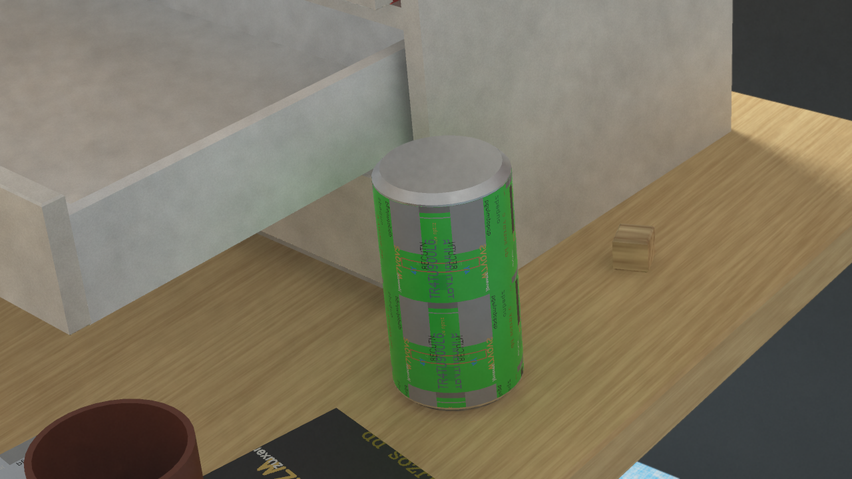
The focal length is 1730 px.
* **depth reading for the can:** 801 millimeters.
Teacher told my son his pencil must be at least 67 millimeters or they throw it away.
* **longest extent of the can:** 134 millimeters.
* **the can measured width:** 64 millimeters.
